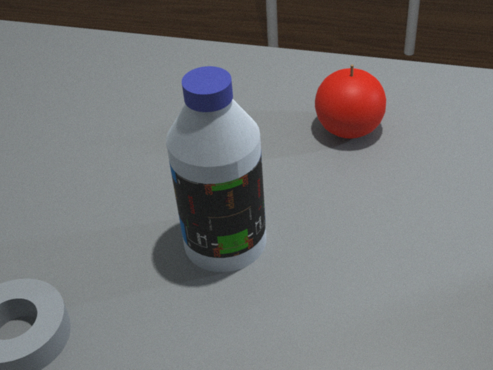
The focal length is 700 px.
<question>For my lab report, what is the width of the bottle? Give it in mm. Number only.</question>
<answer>58</answer>
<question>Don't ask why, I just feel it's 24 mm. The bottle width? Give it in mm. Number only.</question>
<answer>58</answer>
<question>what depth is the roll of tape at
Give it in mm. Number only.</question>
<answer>433</answer>
